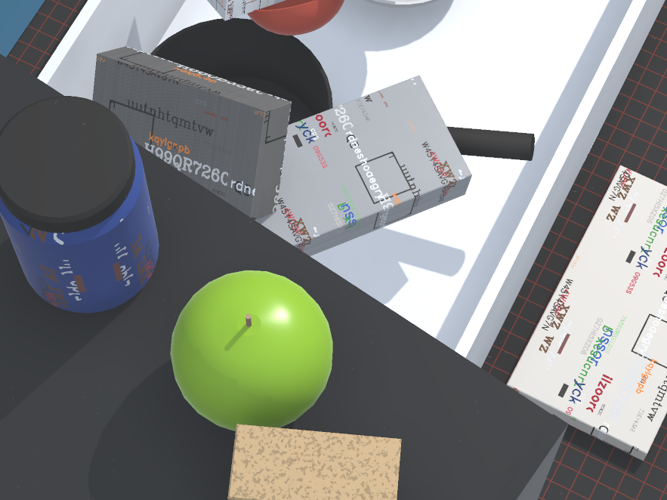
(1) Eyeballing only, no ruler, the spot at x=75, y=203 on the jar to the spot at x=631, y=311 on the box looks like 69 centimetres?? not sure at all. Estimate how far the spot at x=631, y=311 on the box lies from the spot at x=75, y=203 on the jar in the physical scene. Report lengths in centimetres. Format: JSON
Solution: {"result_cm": 76.1}
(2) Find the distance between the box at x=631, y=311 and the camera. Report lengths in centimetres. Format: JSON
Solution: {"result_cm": 145.9}
